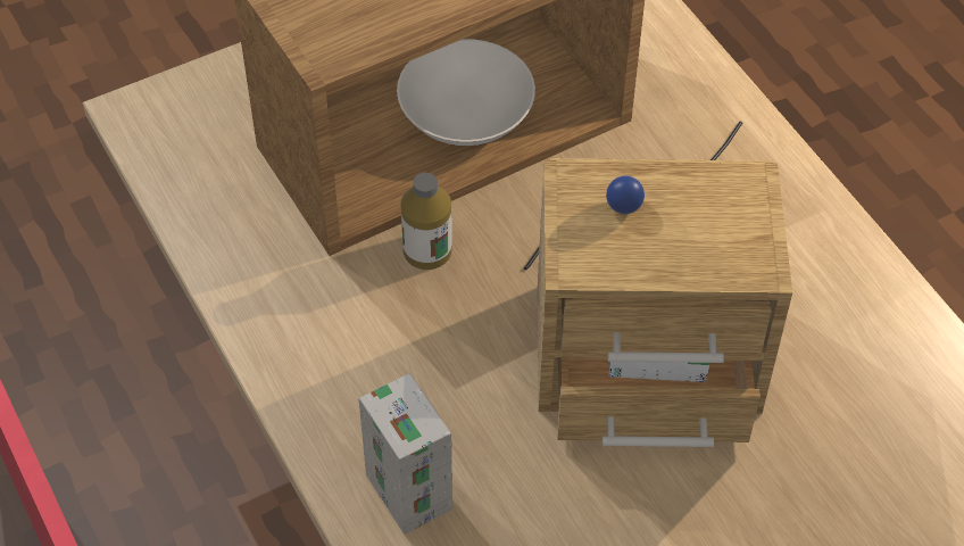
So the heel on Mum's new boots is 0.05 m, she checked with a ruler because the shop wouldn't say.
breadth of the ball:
0.04 m
